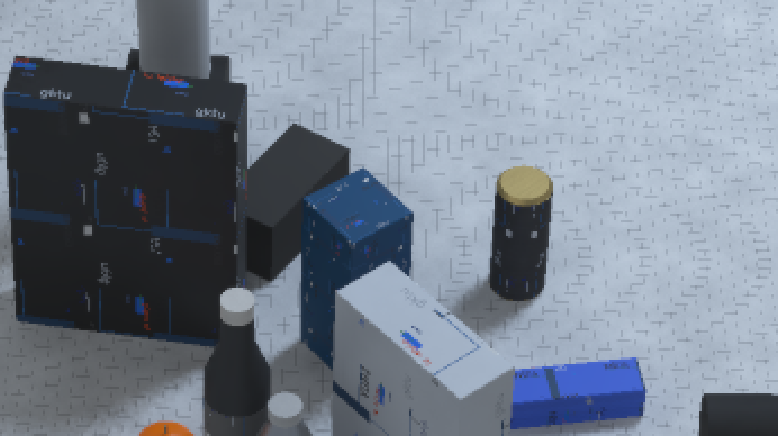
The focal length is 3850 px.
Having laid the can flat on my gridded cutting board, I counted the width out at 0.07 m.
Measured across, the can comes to 0.07 m.
